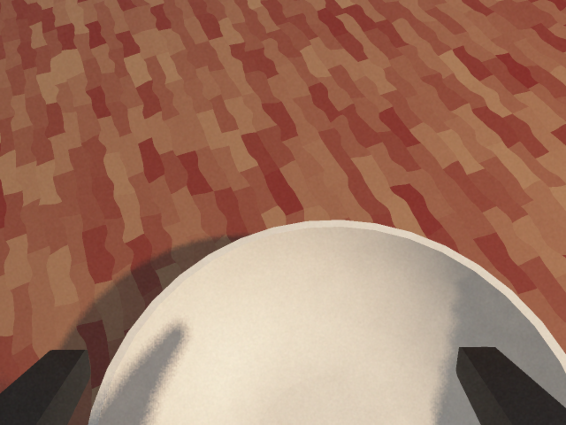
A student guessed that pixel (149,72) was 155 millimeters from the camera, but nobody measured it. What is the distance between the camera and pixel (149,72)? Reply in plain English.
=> It's roughly 316 millimeters from the lens.
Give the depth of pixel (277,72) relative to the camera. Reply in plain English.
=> Pixel (277,72) sits about 307 millimeters away.
